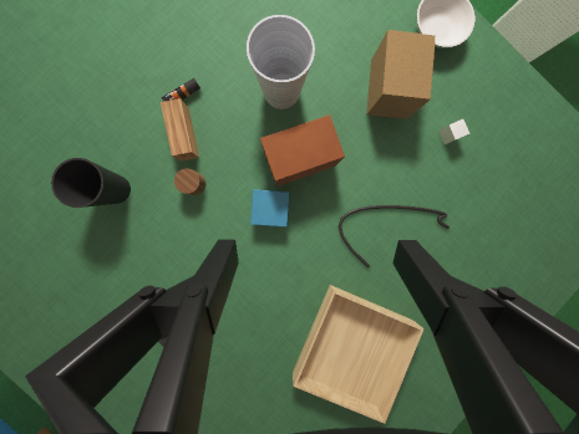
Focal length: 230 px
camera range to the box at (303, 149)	35.2 centimetres
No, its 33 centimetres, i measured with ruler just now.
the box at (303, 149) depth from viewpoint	33 centimetres
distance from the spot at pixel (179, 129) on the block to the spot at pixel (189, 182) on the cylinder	8 centimetres
